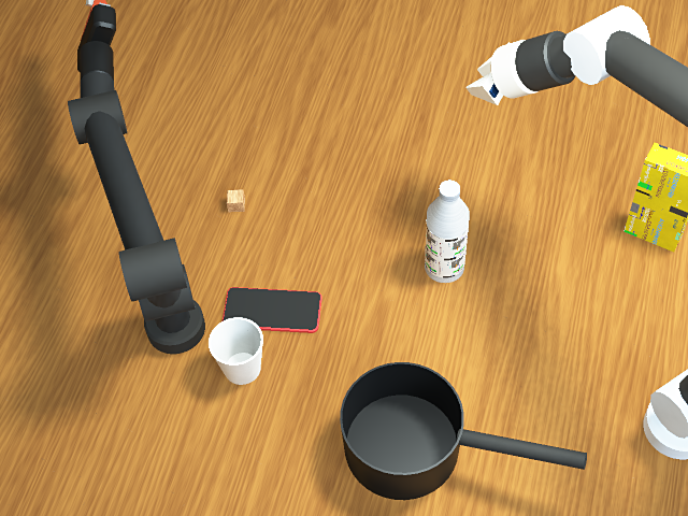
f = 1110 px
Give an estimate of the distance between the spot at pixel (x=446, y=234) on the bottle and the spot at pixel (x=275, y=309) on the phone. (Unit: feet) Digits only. 1
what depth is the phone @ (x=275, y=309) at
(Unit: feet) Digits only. 5.7
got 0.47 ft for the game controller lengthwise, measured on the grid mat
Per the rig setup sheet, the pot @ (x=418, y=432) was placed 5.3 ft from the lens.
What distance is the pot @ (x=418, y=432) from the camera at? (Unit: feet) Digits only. 5.3
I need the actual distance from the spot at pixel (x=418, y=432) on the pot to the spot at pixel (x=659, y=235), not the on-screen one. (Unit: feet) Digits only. 1.7
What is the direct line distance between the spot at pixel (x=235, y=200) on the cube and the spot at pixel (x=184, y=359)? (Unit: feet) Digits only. 1
